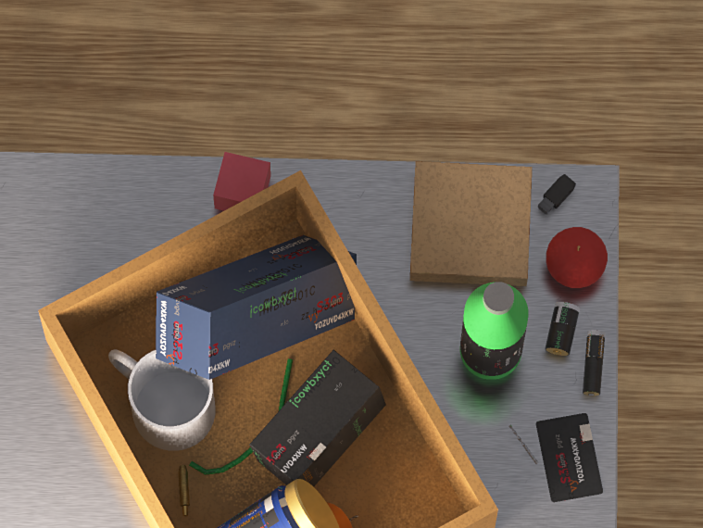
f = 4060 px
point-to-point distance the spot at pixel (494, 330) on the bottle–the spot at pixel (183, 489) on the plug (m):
0.37
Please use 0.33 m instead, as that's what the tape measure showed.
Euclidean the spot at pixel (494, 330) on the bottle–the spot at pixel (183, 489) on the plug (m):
0.33
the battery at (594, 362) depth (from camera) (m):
3.72
